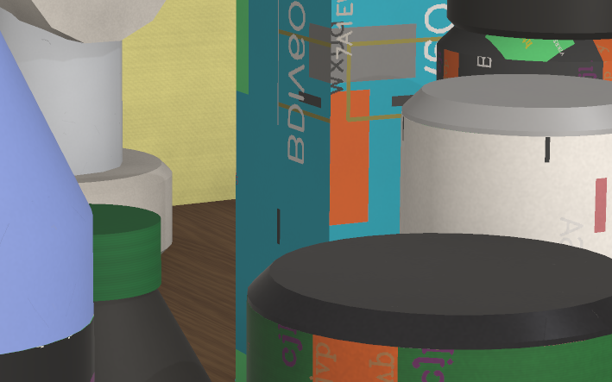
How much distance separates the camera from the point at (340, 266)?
0.455 metres

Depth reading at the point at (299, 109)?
0.724 metres

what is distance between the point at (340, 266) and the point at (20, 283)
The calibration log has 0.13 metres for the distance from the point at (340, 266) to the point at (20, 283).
0.13 metres

